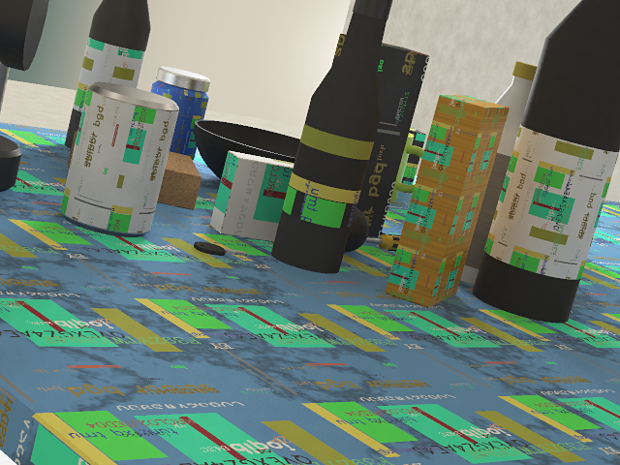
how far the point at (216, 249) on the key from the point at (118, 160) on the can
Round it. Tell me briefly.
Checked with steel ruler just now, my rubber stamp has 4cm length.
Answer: About 11cm, straight-line.
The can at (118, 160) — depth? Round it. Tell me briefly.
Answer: Close to 105cm.
